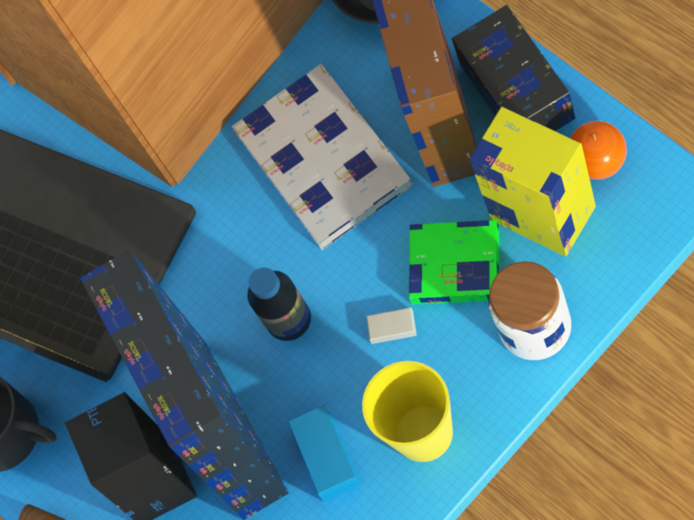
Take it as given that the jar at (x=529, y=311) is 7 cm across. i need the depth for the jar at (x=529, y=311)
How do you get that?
Real size = 7.0 cm (as stated)
Opposite edges: (495, 322), (564, 299)
Size in the image = sqrt((564 - 495)**2 + (322 - 299)**2) = 73 px
Focal length ~ 2110 px
Distance from the camera = focal length * real size / size in the image = 2110 * 7.0 / 73 = 202.3 cm
